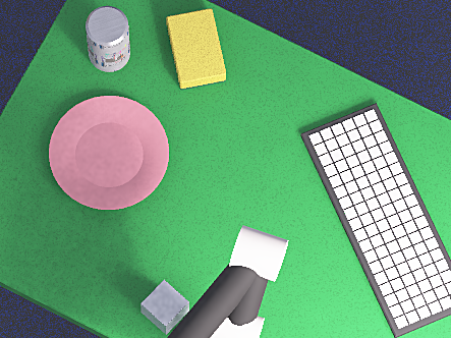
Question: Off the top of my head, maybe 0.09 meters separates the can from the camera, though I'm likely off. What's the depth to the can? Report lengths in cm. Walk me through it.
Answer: True size ≈ 6.3 cm
Edges: (87, 40), (128, 37)
Size in the image = √((128 - 87)² + (40 - 37)²) = 41 px
Focal length ≈ 2440 px
Depth = focal length × true size / size in the image = 2440 × 6.3 / 41 = 374.9 cm
